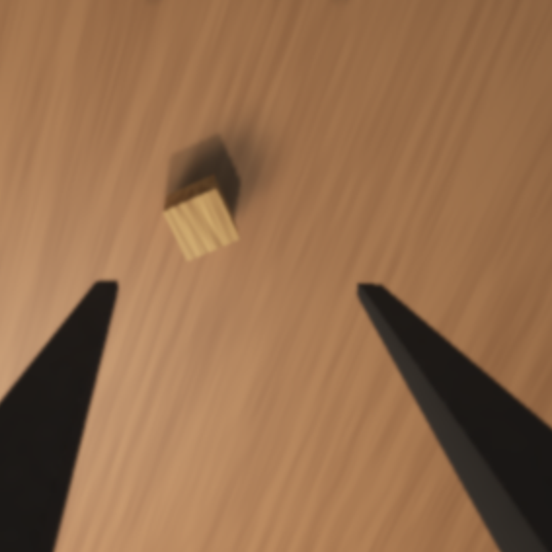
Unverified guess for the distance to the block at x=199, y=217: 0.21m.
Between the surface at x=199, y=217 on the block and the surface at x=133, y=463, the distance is 0.141m.
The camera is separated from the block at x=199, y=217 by 0.212m.
